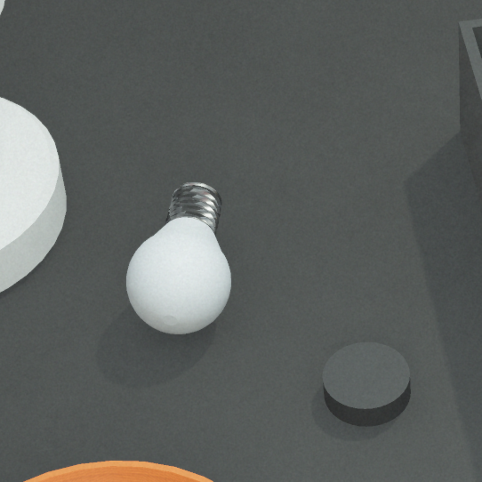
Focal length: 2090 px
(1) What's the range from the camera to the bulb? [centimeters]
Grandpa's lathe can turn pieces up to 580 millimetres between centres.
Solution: 98cm
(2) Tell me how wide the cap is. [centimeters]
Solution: 4cm
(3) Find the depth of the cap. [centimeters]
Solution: 96.5cm
